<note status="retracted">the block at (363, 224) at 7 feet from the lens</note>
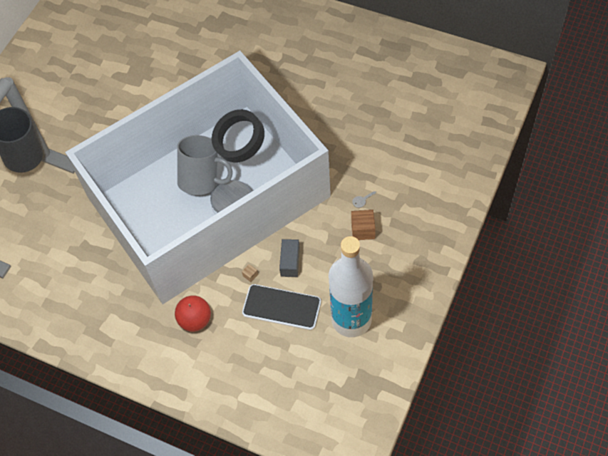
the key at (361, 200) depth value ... 6.2 feet
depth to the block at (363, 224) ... 5.9 feet
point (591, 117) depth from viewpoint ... 9.2 feet
